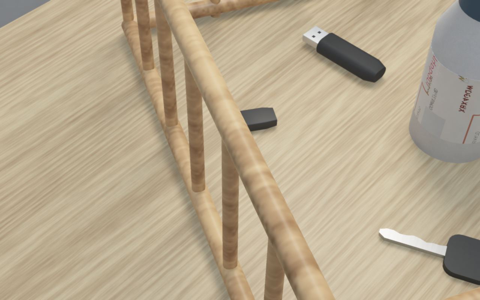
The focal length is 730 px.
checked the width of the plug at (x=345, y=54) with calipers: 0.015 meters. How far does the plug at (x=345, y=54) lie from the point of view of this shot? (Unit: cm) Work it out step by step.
True span = 1.5 cm (as stated)
Opposite edges: (337, 64), (350, 43)
Span in the image = sqrt((350 - 337)^2 + (64 - 43)^2) = 25 px
Depth = focal length * true span / span in the image = 730 * 1.5 / 25 = 43.8 cm
